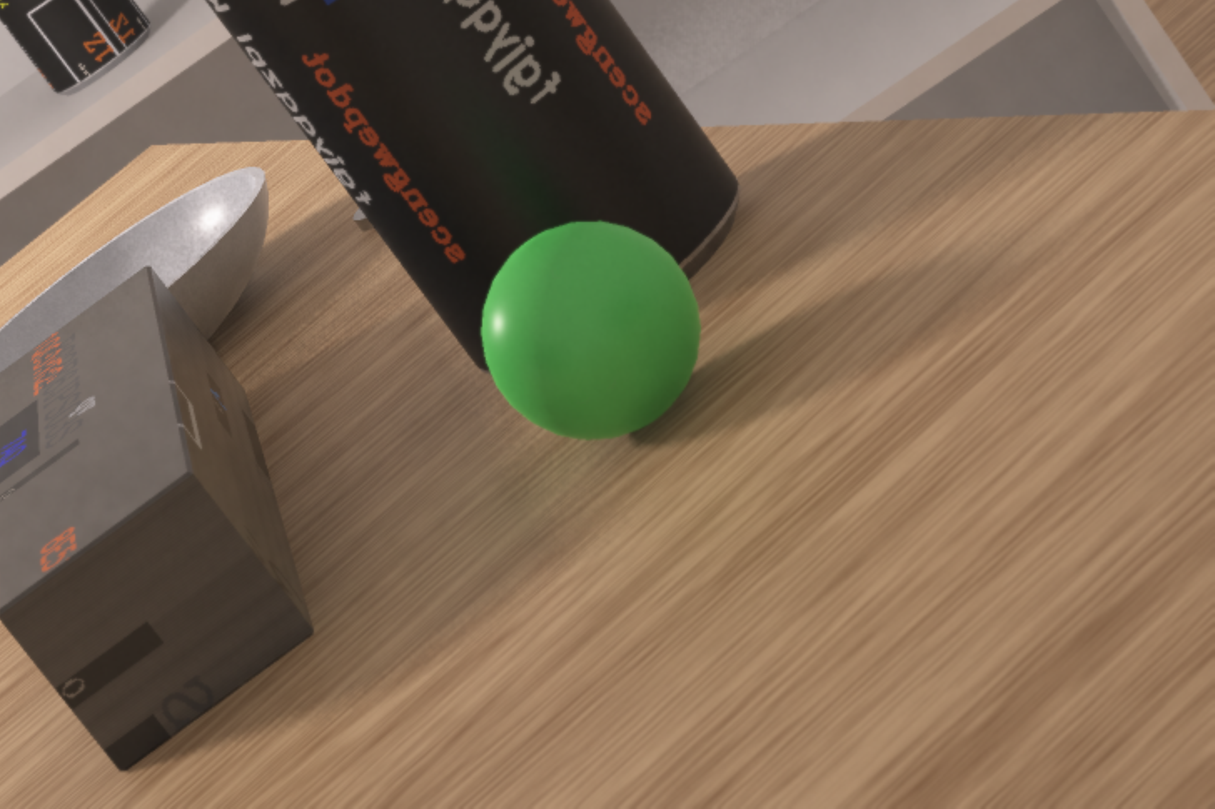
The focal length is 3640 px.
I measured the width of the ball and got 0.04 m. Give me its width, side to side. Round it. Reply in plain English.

0.04 m

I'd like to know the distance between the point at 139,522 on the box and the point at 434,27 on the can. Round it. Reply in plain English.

0.11 m

